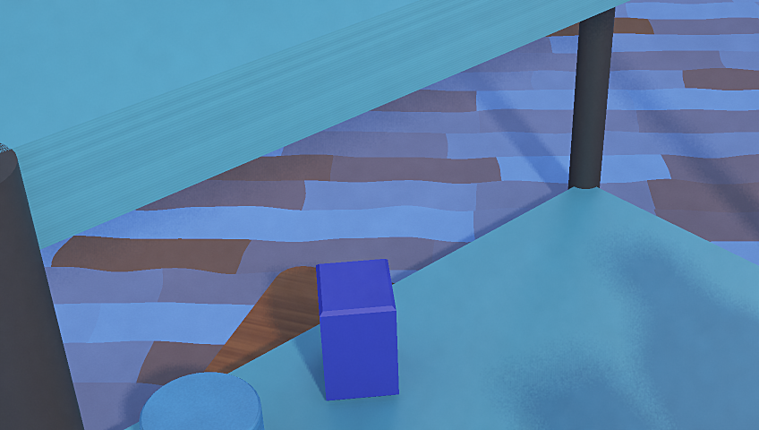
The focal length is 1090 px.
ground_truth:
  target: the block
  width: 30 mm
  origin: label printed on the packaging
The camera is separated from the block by 436 mm.
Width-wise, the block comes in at 30 mm.
